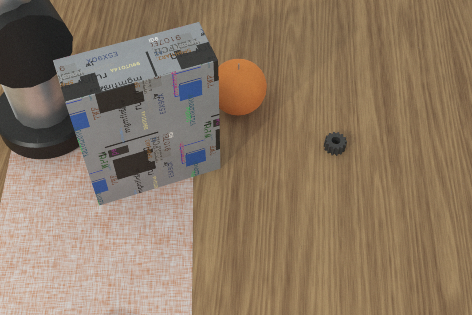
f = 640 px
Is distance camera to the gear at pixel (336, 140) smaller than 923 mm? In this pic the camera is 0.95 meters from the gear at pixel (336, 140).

nope

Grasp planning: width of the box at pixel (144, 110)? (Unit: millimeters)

181 mm

